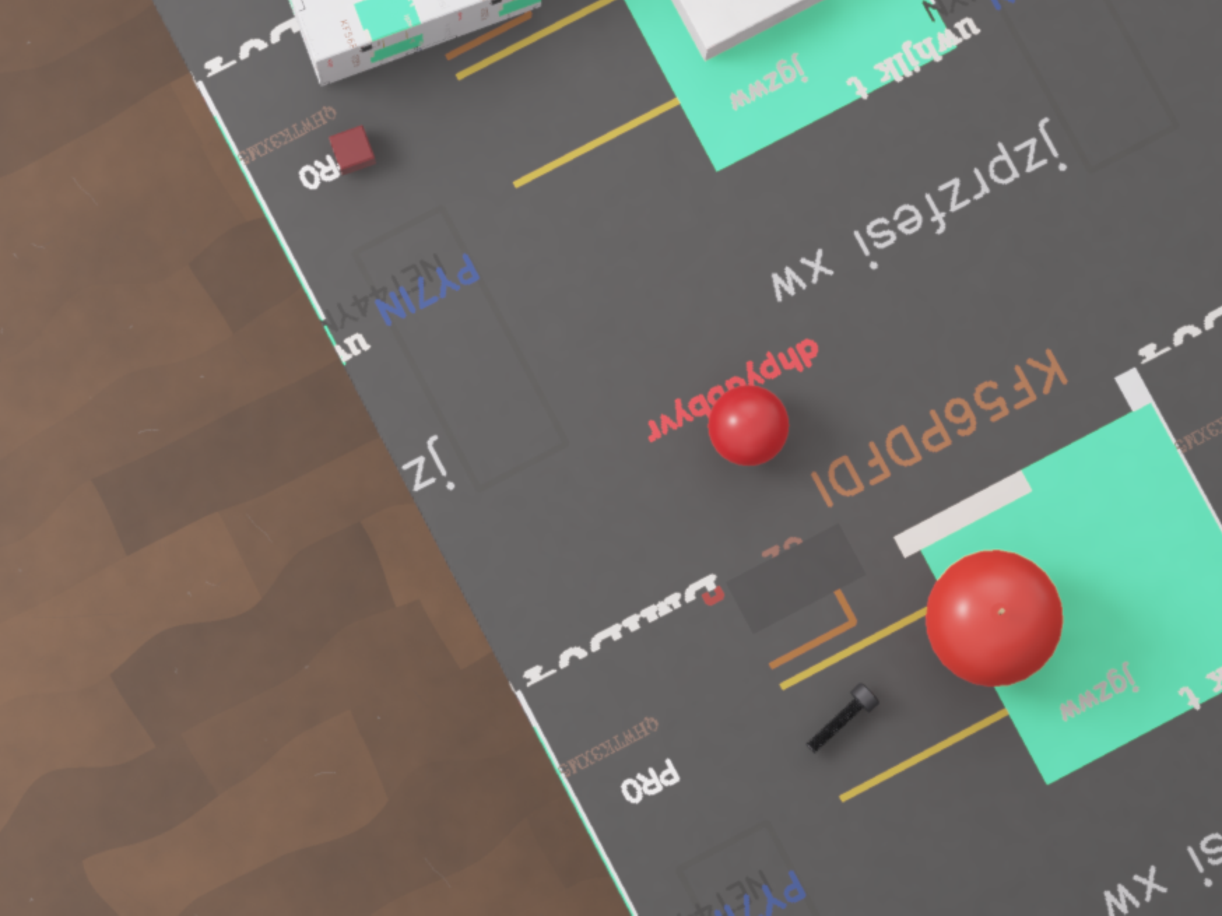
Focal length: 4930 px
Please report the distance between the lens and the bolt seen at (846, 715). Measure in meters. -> Depth: 2.61m.
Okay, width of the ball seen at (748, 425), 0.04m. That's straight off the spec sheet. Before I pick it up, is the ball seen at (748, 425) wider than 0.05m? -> No
